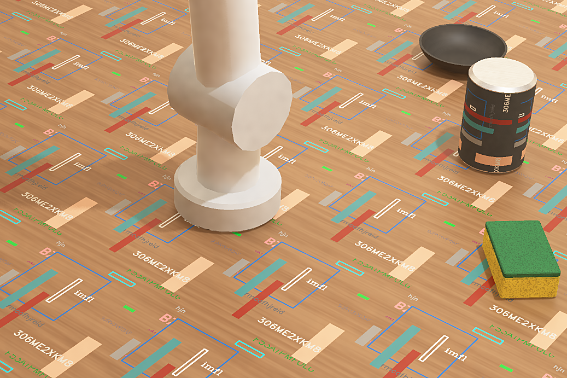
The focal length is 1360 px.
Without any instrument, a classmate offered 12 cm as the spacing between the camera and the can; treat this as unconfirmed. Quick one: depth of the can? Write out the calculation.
Actual span ≈ 12.7 cm
Opposite edges: (489, 173), (505, 58)
Span in the image = √((505 - 489)² + (173 - 58)²) = 116 px
Distance = focal length · actual span / span in the image = 1360 · 12.7 / 116 = 148.9 cm
